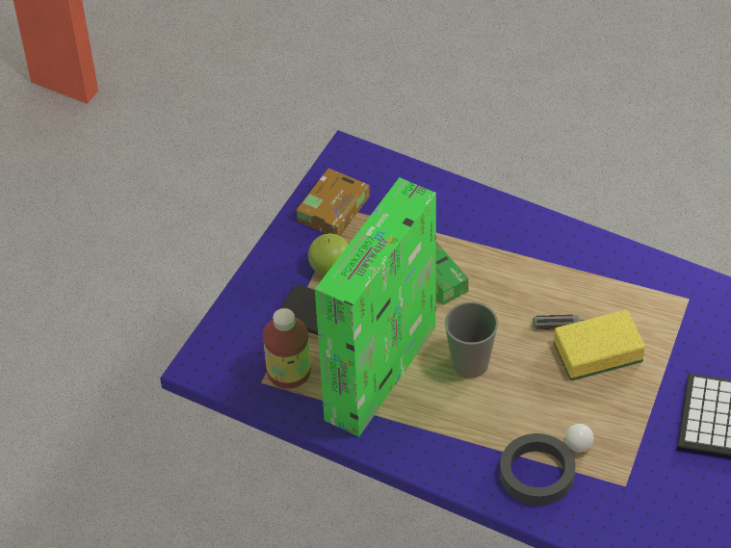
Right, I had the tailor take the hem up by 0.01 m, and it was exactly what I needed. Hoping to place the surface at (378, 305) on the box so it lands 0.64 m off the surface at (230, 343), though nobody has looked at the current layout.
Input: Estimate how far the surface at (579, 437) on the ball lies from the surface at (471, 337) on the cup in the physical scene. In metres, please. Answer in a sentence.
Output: That's roughly 0.23 m.
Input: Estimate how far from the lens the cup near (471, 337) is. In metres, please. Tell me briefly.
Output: About 3.04 m from the camera.
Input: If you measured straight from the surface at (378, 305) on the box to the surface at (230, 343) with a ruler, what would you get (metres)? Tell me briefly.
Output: About 0.34 m, straight-line.
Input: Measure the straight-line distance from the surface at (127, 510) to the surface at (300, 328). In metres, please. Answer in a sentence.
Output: The distance is about 1.02 m.
